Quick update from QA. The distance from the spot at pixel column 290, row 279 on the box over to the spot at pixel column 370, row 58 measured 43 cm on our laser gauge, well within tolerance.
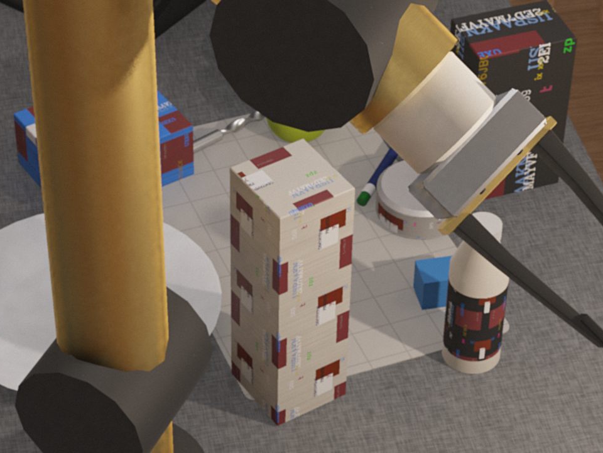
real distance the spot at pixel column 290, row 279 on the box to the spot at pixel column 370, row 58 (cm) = 43
